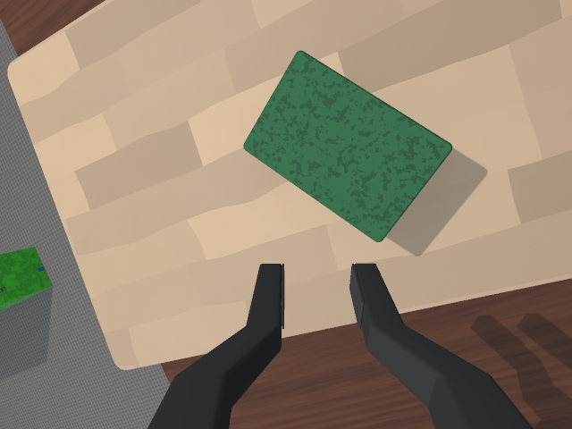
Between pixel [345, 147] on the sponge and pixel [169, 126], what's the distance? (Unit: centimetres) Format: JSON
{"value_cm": 14.5}
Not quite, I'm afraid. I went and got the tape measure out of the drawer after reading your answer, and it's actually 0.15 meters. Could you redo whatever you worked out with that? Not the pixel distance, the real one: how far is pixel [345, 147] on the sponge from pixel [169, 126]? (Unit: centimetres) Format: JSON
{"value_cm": 15}
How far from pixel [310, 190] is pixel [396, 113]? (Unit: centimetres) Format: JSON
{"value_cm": 6.7}
